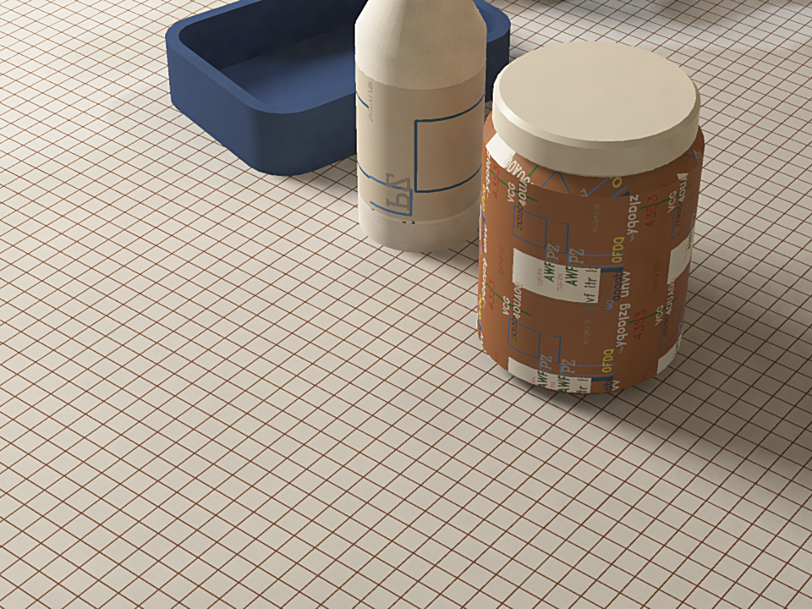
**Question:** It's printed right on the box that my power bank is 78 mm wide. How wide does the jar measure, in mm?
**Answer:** It measures about 80 mm.

